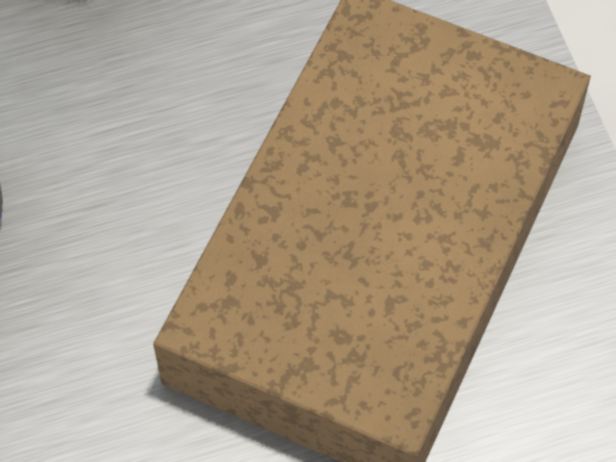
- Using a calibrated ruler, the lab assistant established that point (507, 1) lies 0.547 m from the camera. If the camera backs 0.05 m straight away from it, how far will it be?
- Going by the figure you gave, it's 0.597 m.
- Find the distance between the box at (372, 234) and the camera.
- It's 0.477 m away.
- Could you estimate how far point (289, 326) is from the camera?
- 0.464 m.
